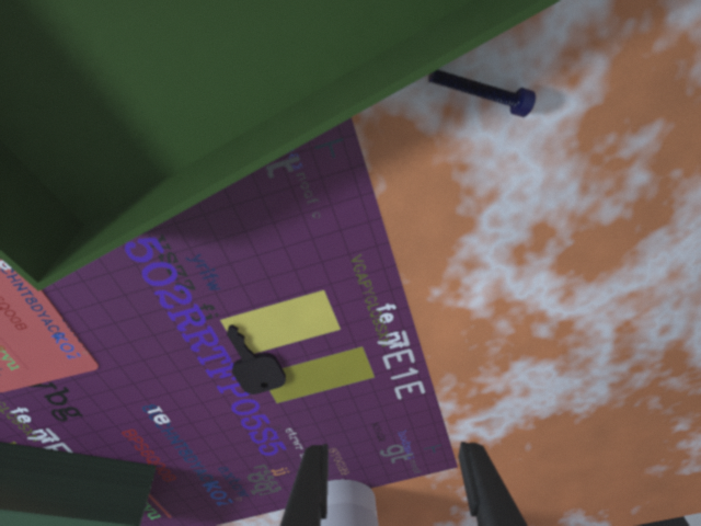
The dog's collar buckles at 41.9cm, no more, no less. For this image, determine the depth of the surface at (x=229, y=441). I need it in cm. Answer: 27
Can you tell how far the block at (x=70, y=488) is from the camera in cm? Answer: 25.1
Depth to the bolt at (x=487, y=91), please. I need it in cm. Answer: 16.9
